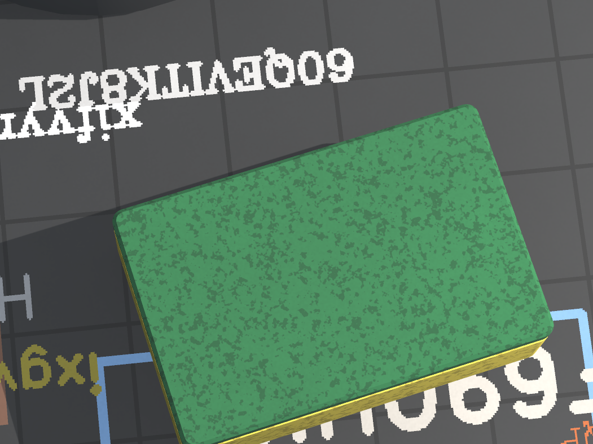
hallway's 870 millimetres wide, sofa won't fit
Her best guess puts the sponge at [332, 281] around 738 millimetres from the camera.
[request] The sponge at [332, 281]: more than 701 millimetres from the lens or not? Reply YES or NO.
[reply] NO.
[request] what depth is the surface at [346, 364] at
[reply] 560 millimetres.
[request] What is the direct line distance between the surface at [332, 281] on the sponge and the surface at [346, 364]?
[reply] 22 millimetres.
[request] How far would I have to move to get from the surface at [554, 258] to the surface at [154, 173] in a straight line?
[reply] 110 millimetres.
